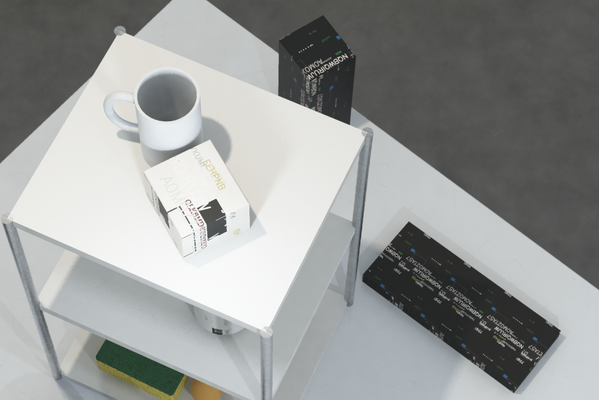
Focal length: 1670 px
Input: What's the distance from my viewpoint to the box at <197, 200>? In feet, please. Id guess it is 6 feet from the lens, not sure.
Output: Looks like 5.4 feet.
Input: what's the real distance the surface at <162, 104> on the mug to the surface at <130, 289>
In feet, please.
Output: 0.9 feet or so.
